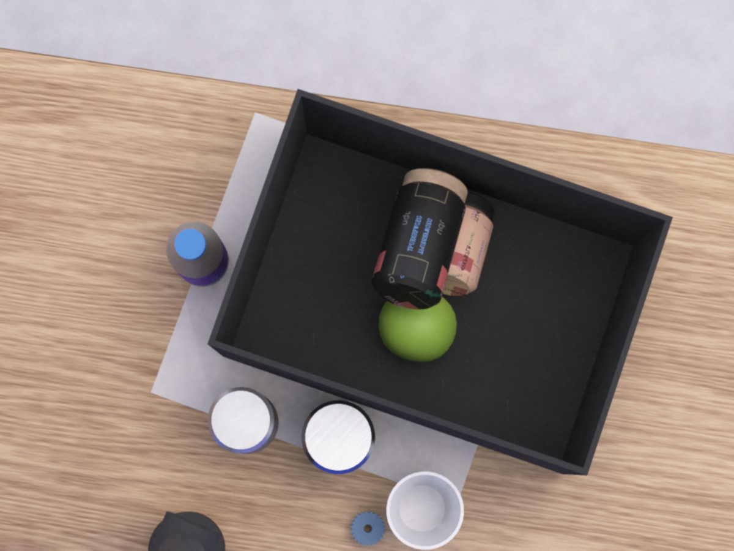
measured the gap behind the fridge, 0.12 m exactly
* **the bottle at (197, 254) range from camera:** 1.9 m
